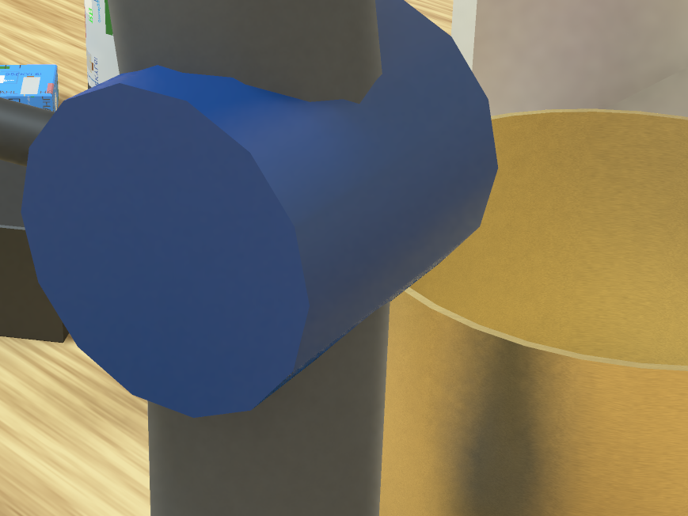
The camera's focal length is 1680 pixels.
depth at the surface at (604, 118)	0.666 m
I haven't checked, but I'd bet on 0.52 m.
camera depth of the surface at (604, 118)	0.666 m
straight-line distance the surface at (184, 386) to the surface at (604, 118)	0.312 m
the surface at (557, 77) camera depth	0.884 m
